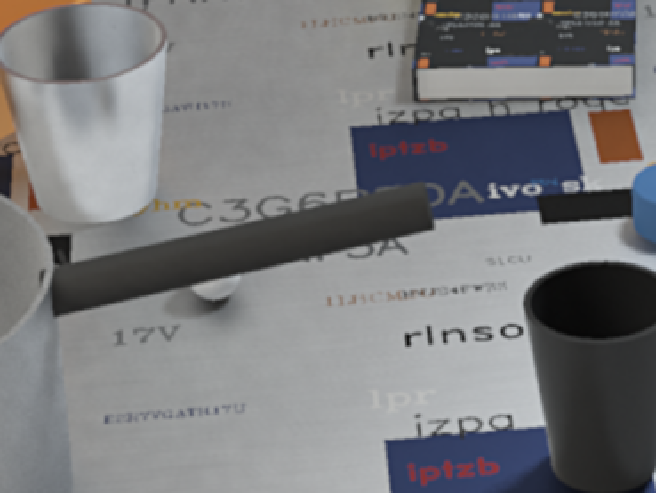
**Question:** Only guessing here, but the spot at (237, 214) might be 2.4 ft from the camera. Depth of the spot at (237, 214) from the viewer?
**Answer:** It's roughly 5.6 ft from the lens.

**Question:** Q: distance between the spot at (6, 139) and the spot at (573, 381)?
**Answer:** Straight line: 1.5 ft.

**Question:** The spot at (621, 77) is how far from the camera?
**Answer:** Close to 5.9 ft.

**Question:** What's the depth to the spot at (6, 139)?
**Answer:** Approximately 5.9 ft.

